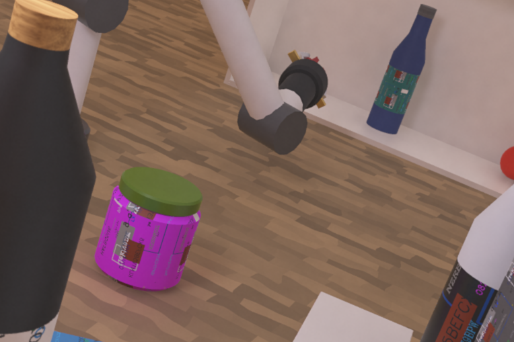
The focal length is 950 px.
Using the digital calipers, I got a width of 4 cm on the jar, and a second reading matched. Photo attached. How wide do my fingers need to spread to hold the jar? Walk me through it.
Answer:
True span ≈ 4.0 cm (as stated)
No estimate is needed, so the answer is 4.0 cm.
